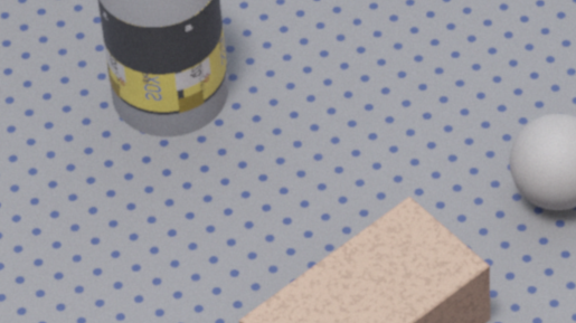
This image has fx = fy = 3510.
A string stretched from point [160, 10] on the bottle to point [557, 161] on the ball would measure 0.17 m.
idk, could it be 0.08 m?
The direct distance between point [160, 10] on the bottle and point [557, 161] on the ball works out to 0.17 m.
